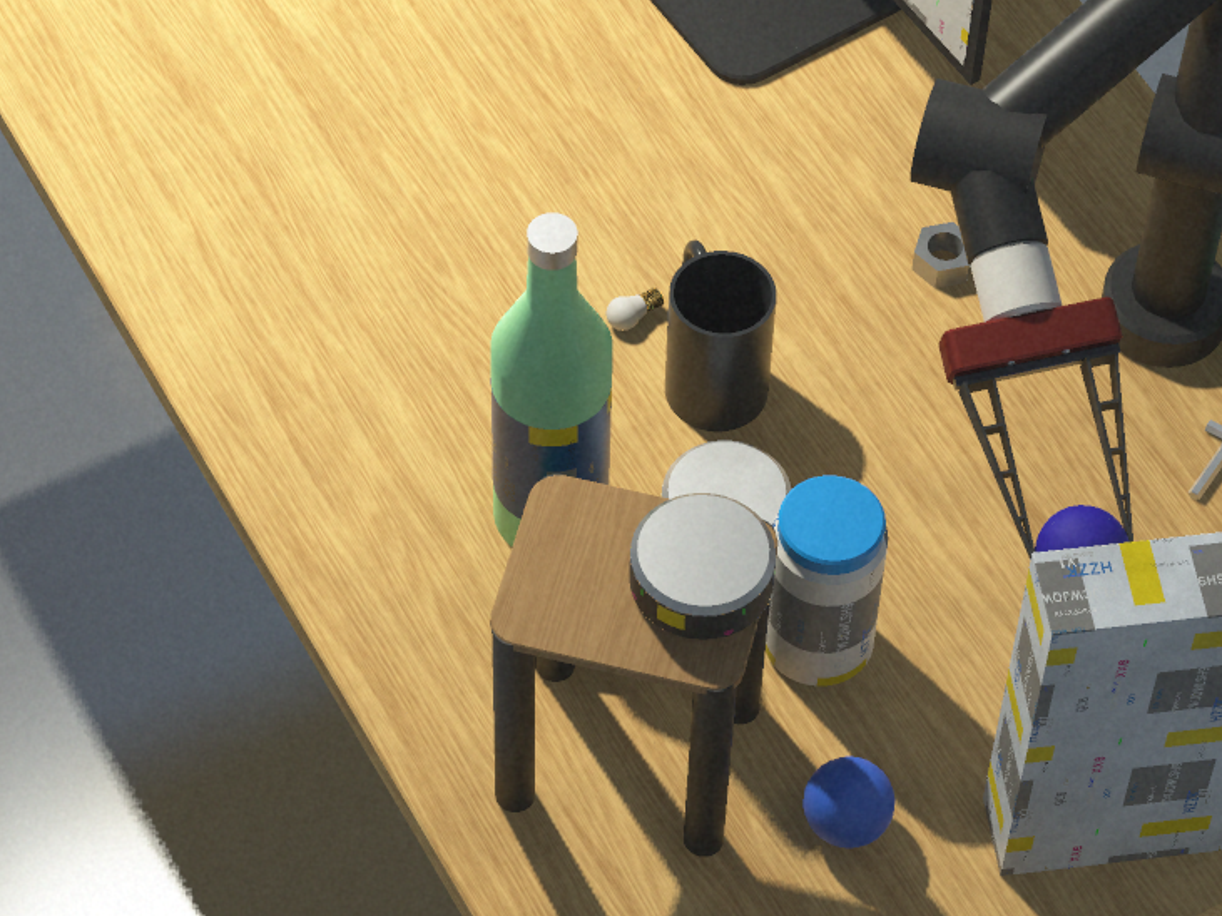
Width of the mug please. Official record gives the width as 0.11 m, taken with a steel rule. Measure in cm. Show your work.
Physical span ~ 11.0 cm (your figure)
There's nothing to calculate: the width is 11.0 cm.
